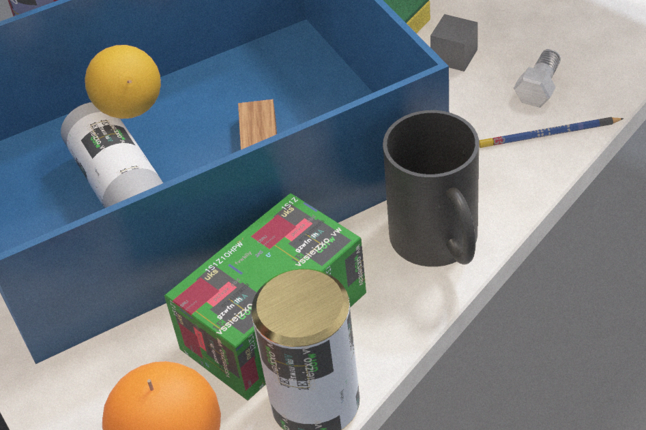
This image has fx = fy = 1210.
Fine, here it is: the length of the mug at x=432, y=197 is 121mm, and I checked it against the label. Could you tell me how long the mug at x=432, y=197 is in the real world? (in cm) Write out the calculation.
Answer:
True size ≈ 12.1 cm (as stated)
There's nothing to calculate: the length is 12.1 cm.
